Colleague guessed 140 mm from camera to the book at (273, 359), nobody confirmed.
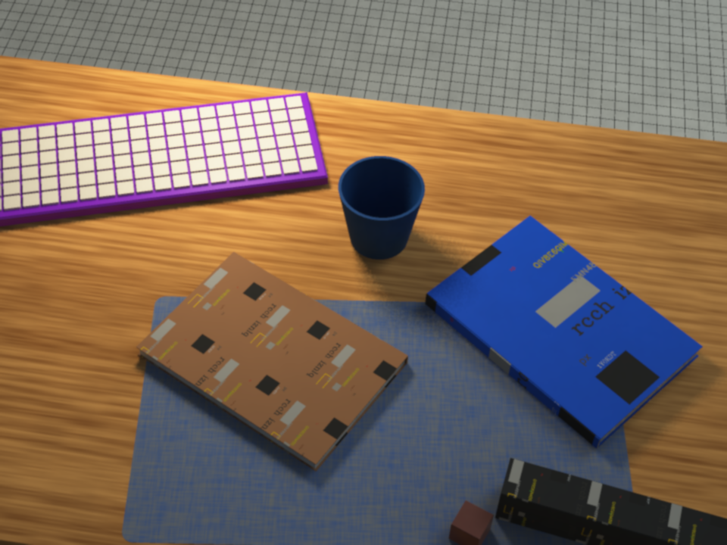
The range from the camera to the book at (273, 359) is 1133 mm.
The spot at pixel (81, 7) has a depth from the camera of 2399 mm.
